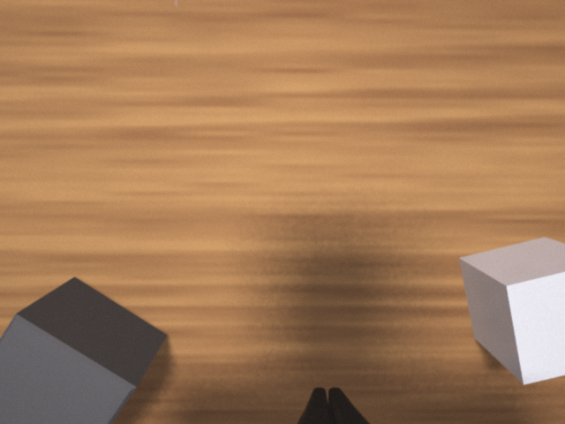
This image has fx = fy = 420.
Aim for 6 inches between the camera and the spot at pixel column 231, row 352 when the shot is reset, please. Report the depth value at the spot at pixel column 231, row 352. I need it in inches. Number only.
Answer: 5.4
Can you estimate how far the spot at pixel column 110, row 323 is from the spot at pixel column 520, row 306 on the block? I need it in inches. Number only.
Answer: 4.4
